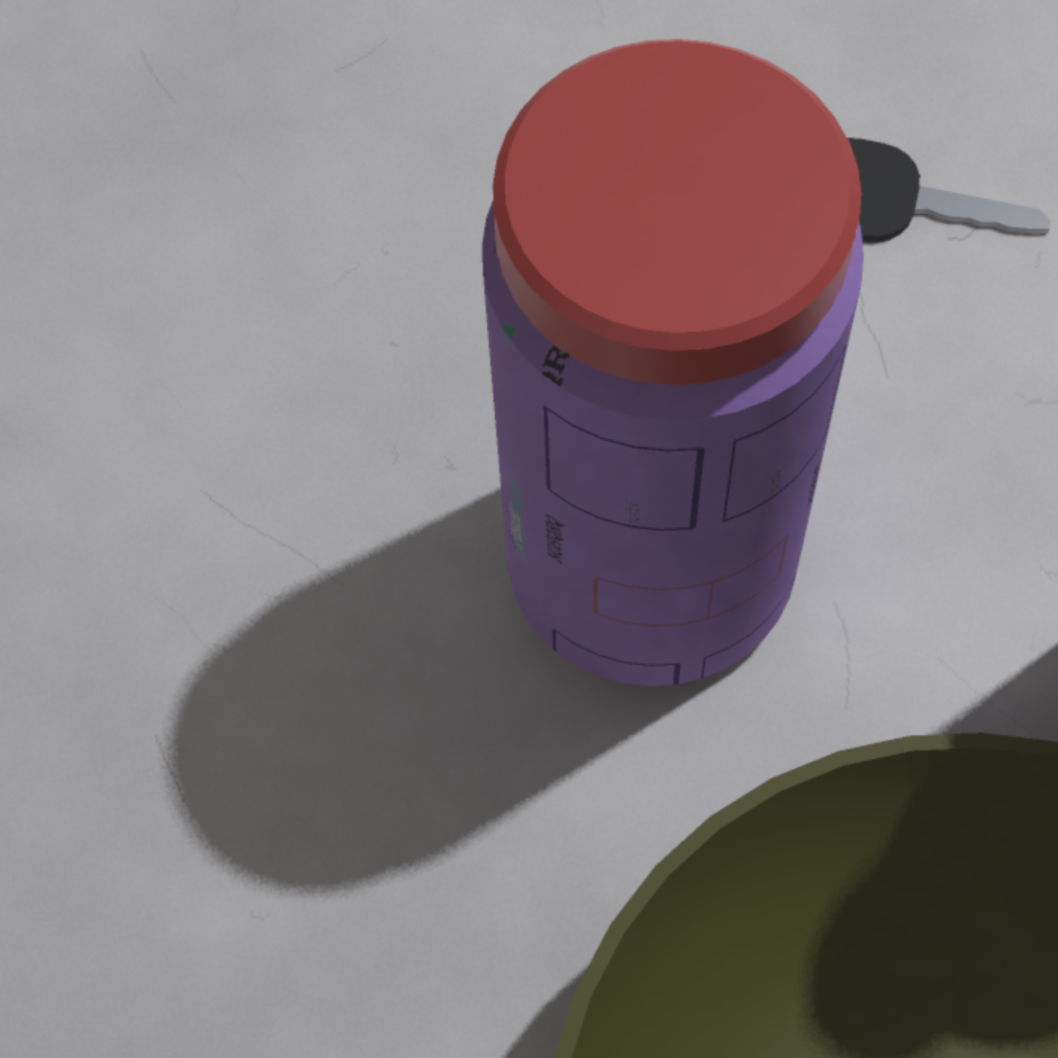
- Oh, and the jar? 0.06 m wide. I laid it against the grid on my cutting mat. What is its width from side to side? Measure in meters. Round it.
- 0.06 m
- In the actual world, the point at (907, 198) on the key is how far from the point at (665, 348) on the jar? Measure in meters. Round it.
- 0.19 m
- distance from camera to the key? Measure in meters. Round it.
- 0.5 m
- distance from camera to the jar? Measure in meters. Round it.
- 0.32 m
